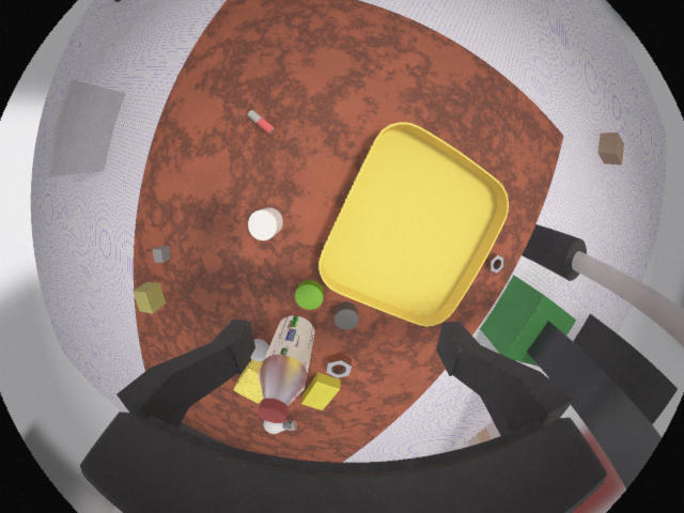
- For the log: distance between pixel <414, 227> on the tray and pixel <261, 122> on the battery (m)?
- about 0.243 m
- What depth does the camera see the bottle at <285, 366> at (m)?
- about 0.223 m
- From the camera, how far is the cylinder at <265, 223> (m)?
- about 0.265 m
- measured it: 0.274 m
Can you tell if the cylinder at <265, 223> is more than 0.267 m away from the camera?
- yep
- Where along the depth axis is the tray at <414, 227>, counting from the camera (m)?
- about 0.302 m
